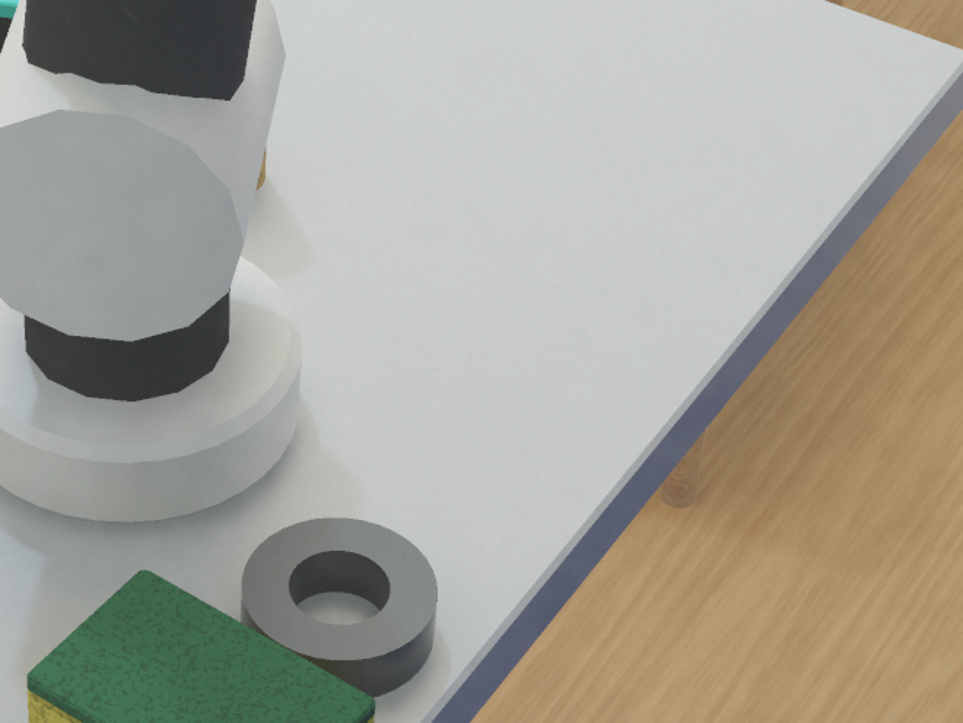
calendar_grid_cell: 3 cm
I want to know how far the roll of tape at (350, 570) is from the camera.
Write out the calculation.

True size ≈ 6.4 cm
Edges: (260, 544), (433, 642)
Size in pixels = √((433 - 260)² + (642 - 544)²) = 199 px
Focal length ≈ 2880 px
Depth = focal length × true size / size in pixels = 2880 × 6.4 / 199 = 92.6 cm
